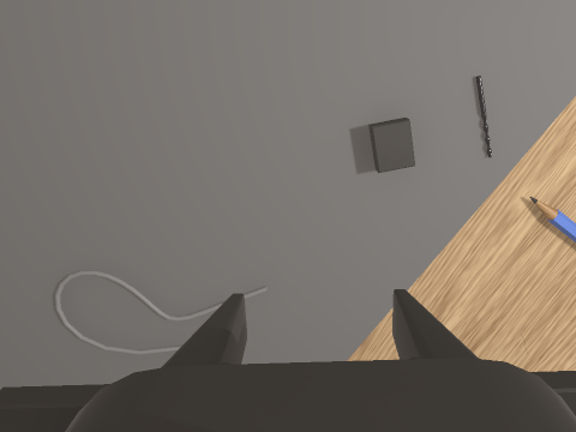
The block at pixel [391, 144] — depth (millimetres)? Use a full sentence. Along the camera's viewing axis, the block at pixel [391, 144] is 306 millimeters out.
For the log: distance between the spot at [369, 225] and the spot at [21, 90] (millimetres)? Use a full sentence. The 3D distance between the spot at [369, 225] and the spot at [21, 90] comes to 251 millimeters.
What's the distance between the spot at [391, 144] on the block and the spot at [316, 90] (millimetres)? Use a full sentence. A straight line from the spot at [391, 144] on the block to the spot at [316, 90] would be 62 millimeters long.
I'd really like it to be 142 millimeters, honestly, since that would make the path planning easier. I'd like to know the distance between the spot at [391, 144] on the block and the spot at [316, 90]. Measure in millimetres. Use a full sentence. Between the spot at [391, 144] on the block and the spot at [316, 90], the distance is 62 millimeters.
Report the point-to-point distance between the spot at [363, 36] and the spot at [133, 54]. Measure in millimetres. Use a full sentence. Going straight from the spot at [363, 36] to the spot at [133, 54] covers 149 millimeters.
